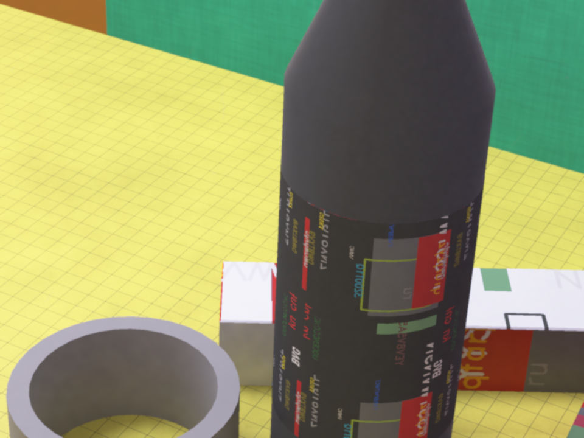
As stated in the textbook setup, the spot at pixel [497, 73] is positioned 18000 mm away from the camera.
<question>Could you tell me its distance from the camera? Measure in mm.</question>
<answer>Roughly 1106 mm. The 18000 mm figure must have the wrong number or unit.</answer>
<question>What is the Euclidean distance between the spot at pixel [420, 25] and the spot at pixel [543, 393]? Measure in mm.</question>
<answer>246 mm.</answer>
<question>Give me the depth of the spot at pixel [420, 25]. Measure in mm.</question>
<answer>491 mm.</answer>
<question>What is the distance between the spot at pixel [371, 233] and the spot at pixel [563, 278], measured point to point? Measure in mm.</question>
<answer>198 mm.</answer>
